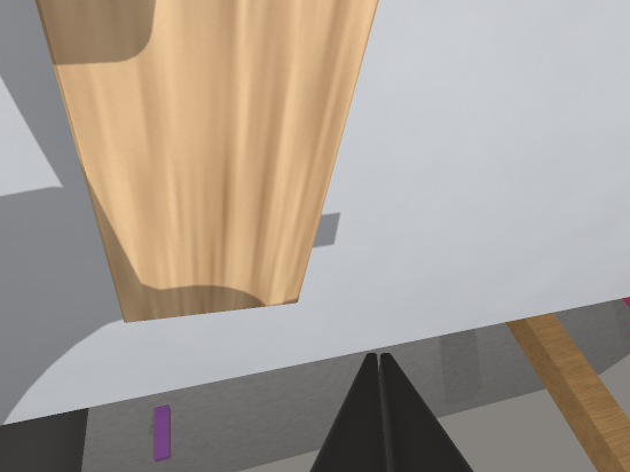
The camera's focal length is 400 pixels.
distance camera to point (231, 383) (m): 2.465
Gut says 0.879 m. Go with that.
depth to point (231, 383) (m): 2.465
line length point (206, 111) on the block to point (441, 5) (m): 0.092
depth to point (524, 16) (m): 0.132
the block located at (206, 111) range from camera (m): 0.072
